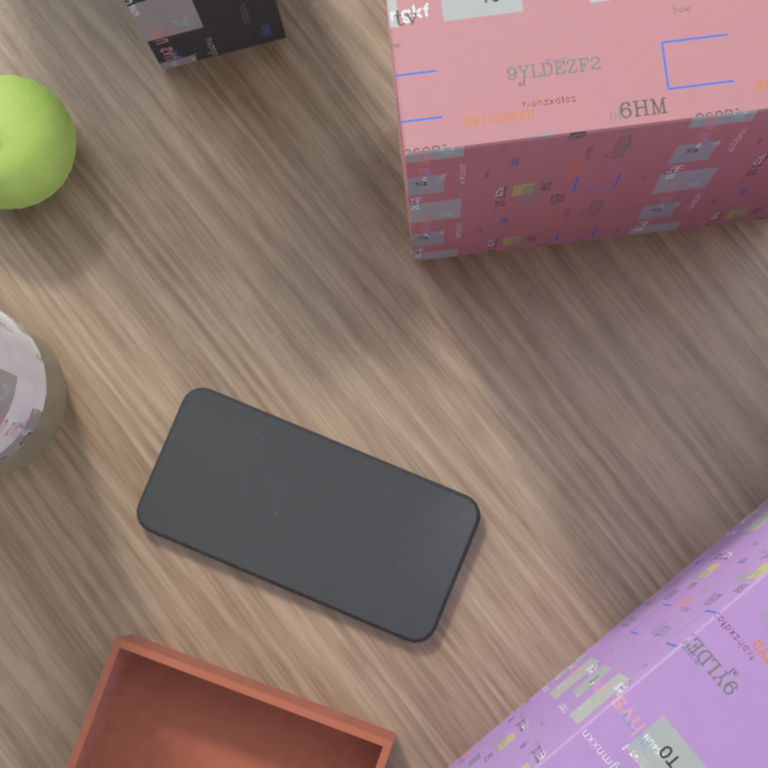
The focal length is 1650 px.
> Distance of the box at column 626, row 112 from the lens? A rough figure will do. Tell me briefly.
About 23 in.
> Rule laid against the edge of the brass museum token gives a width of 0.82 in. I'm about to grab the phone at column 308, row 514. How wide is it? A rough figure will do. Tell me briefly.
Maybe 3 in.
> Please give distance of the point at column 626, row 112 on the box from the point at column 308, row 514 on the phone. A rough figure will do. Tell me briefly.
10 in
